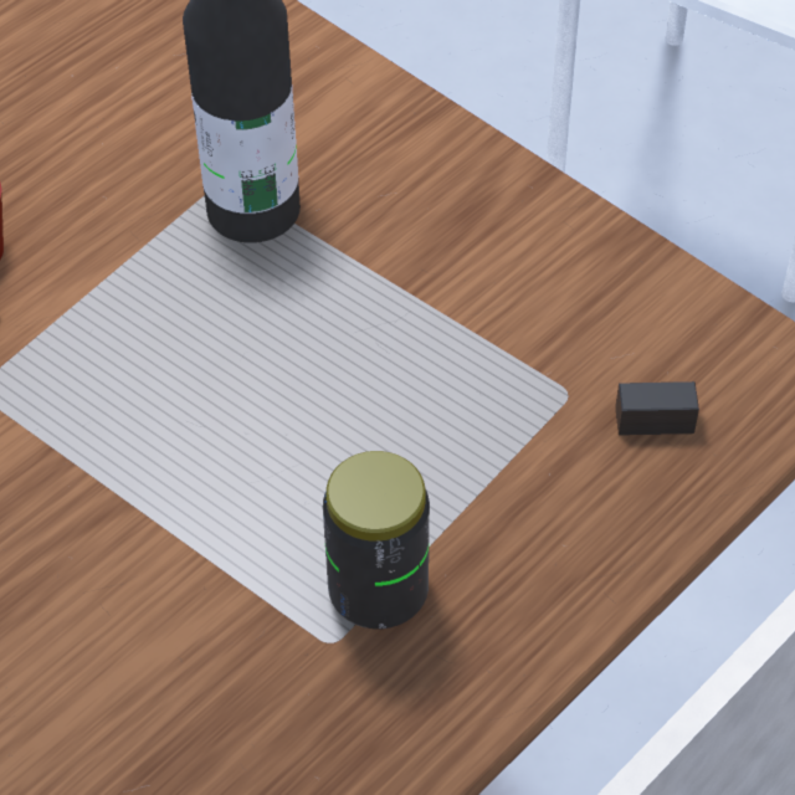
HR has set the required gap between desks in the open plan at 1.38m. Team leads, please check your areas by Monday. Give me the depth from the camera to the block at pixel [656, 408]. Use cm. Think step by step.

Actual size ≈ 4.3 cm
Edge pixels: (657, 383), (657, 434)
Size in the image = 434 − 383 = 51 px
Focal length ≈ 1890 px
Depth = focal length × actual size ÷ size in the image = 1890 × 4.3 ÷ 51 = 159.4 cm
